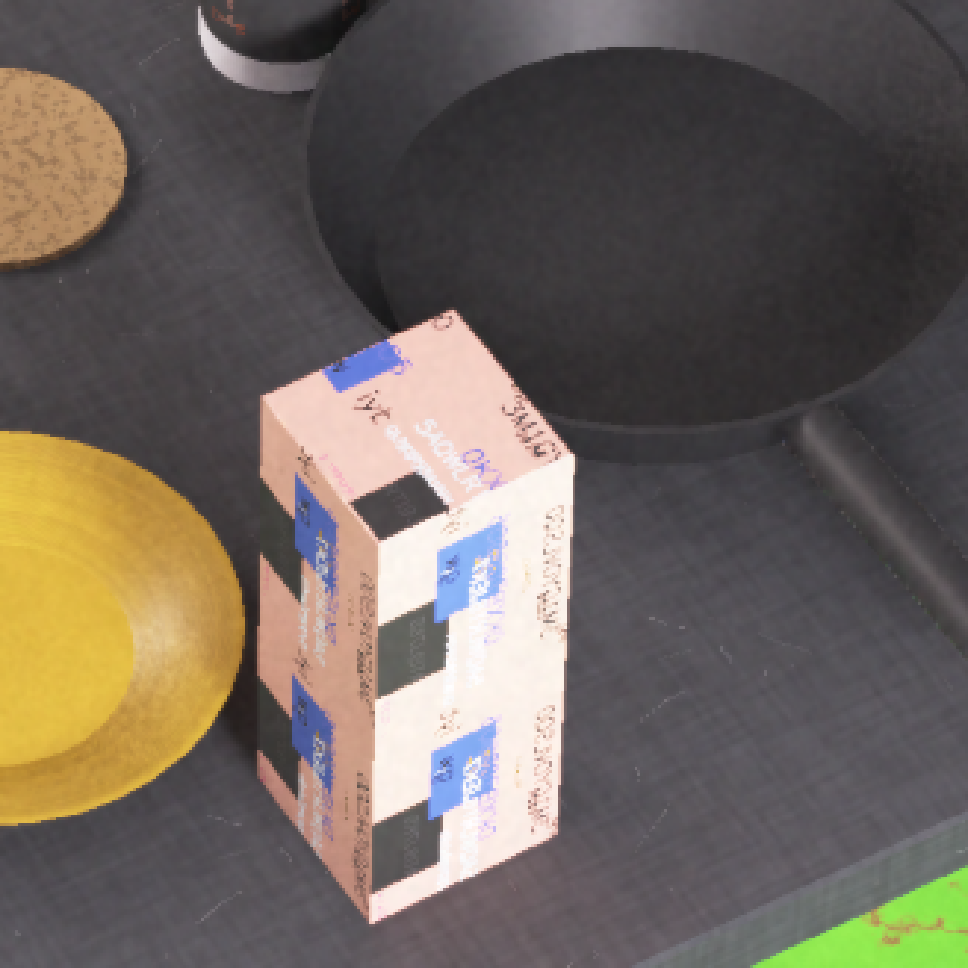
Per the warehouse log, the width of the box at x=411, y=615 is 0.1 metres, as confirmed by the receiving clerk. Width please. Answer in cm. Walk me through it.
Real span ≈ 10.0 cm (as stated)
So the width is 10.0 cm.
